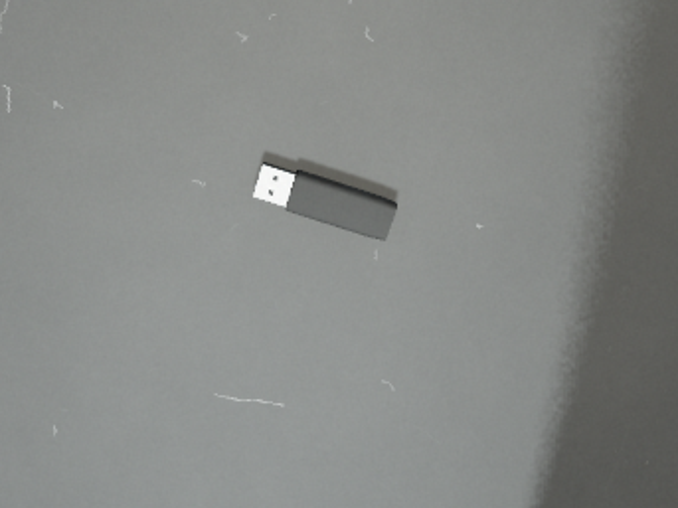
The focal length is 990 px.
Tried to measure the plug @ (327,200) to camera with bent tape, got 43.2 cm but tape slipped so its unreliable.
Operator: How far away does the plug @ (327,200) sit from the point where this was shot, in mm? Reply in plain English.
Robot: The camera is separated from the plug @ (327,200) by 345 millimetres.
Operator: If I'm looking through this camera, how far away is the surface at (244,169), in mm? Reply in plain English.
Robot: The depth of the surface at (244,169) is 351 millimetres.
